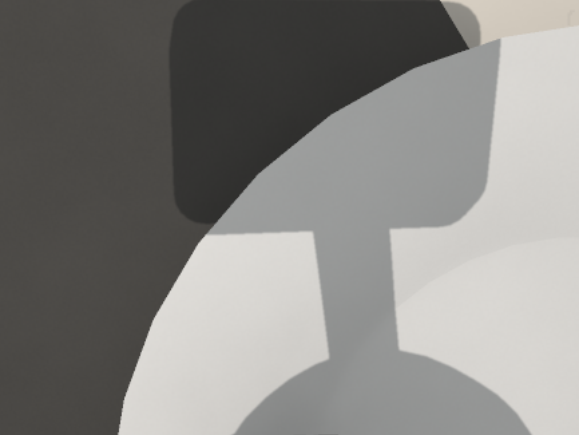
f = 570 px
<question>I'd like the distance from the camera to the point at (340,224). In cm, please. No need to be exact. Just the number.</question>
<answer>13</answer>
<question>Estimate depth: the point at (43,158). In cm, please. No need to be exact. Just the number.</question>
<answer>13</answer>
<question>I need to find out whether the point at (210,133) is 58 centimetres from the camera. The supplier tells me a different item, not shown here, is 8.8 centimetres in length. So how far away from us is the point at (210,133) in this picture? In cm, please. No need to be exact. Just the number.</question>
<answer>13</answer>
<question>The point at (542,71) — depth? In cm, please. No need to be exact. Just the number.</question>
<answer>12</answer>
